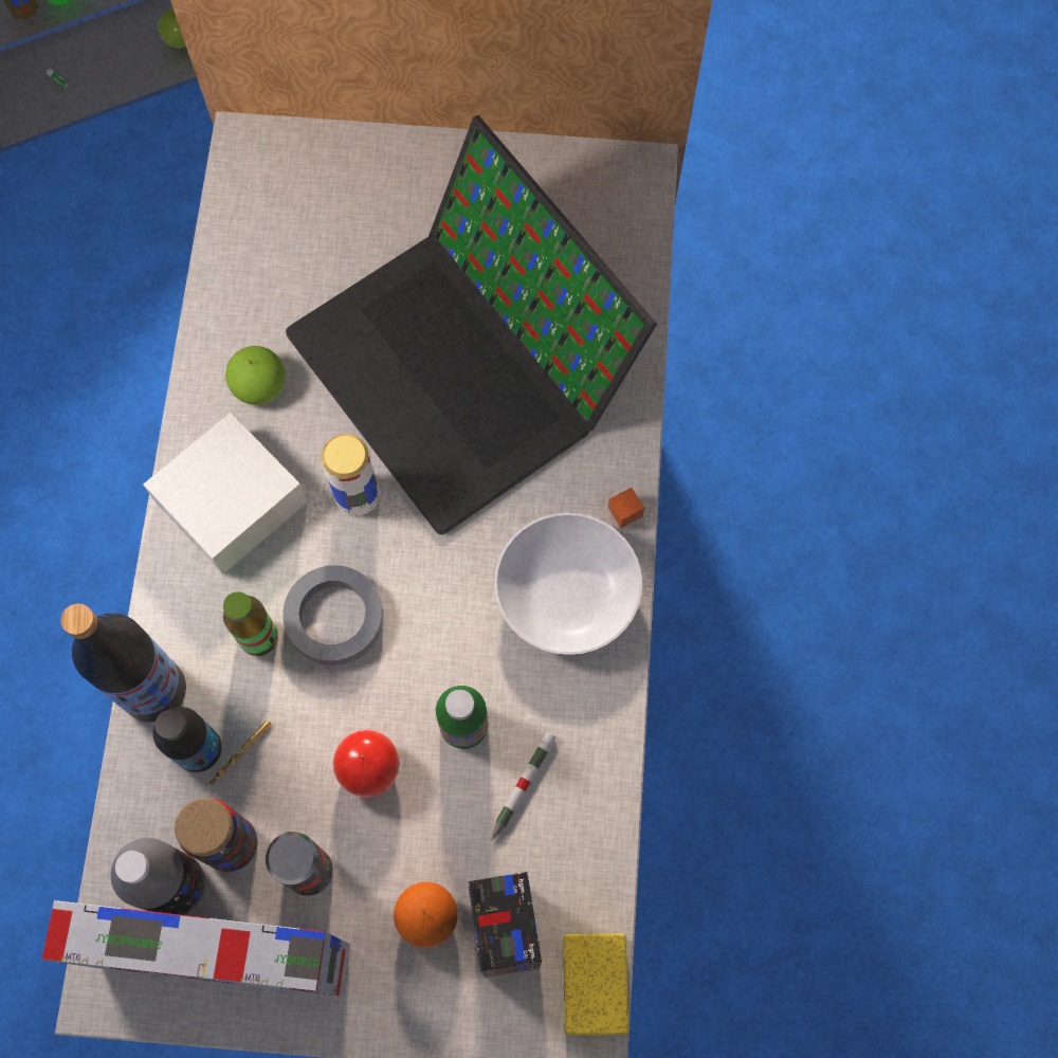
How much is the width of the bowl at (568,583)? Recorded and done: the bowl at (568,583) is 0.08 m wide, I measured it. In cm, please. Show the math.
Real size = 8.0 cm, as given
No estimate is needed, so the answer is 8.0 cm.
